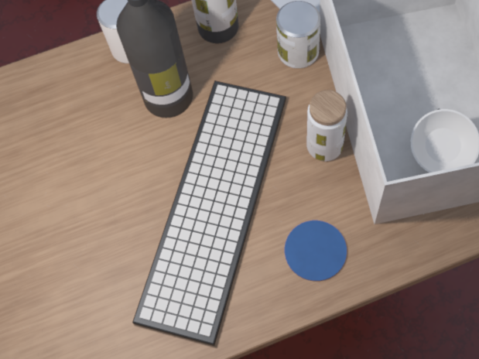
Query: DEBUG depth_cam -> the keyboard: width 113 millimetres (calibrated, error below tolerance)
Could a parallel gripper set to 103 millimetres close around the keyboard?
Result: no
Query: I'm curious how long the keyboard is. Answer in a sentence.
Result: It's 377 millimetres long.
